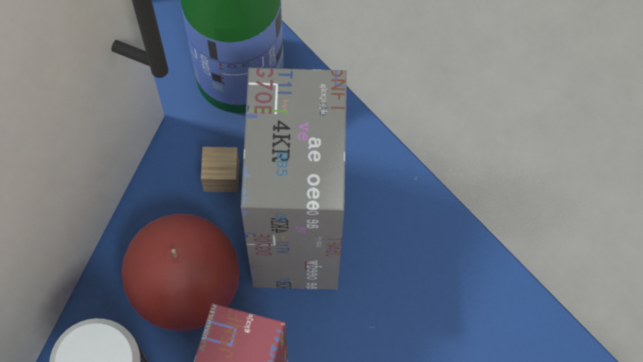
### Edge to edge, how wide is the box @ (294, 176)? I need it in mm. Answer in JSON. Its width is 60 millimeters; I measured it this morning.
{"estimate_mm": 60}

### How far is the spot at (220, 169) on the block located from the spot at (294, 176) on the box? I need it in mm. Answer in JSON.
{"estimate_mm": 164}

